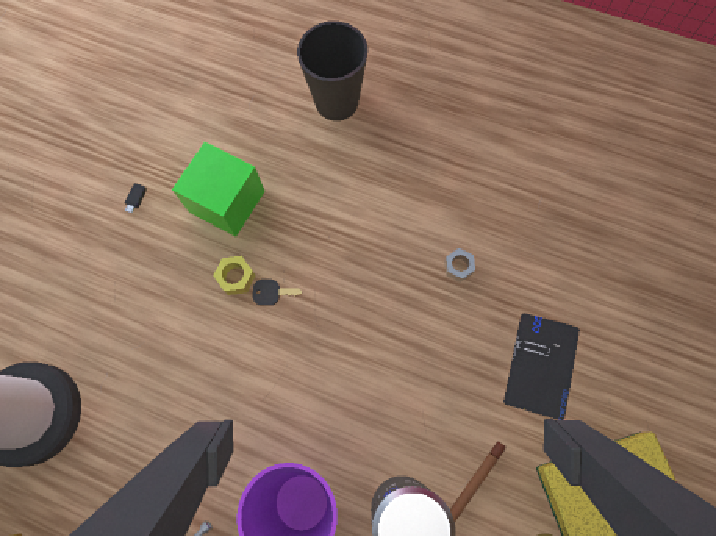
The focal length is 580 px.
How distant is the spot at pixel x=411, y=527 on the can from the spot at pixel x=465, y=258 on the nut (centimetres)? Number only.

25.9

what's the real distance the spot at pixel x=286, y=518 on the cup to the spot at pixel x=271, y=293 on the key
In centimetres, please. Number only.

19.6

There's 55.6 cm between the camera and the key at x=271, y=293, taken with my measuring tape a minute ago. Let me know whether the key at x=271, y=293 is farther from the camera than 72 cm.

no

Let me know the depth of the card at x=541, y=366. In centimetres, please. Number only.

53.6

